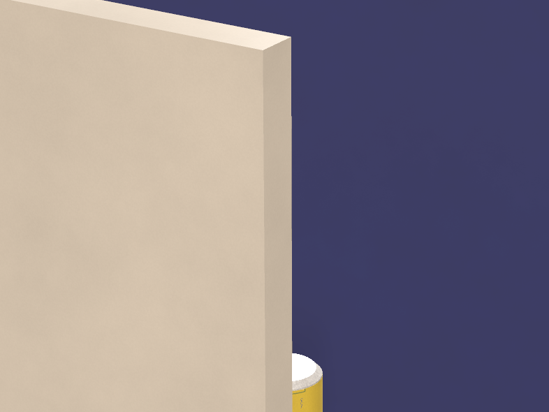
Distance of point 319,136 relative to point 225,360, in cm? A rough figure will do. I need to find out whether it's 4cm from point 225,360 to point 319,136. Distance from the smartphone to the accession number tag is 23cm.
62cm
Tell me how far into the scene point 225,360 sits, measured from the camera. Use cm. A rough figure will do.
103cm
